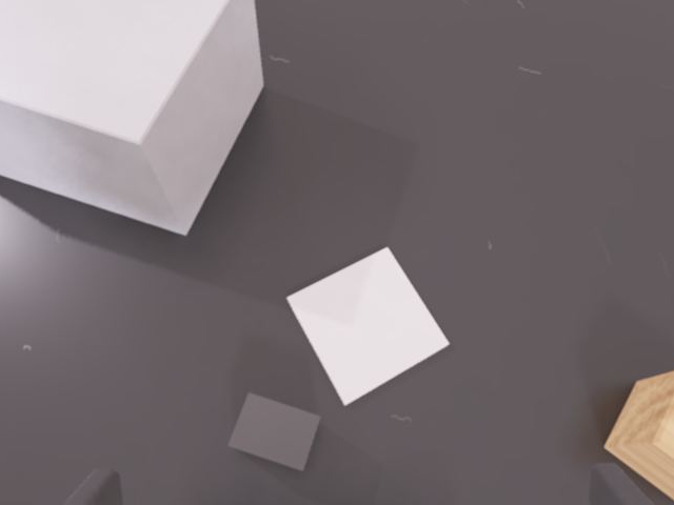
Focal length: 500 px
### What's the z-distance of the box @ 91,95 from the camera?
Roughly 18.4 centimeters.

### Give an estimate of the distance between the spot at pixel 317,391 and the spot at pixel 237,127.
Looks like 14.1 centimeters.

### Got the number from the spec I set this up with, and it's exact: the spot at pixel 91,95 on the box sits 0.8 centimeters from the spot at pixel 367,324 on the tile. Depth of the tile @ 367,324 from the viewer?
22.8 centimeters, roughly.

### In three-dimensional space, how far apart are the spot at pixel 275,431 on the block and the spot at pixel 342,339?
My estimate is 5.3 centimeters.

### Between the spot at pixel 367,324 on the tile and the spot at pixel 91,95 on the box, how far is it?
It looks closer to 14.2 centimeters, so I'd double-check that 0.8 centimeters.

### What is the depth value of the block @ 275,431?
About 18.9 centimeters from the camera.

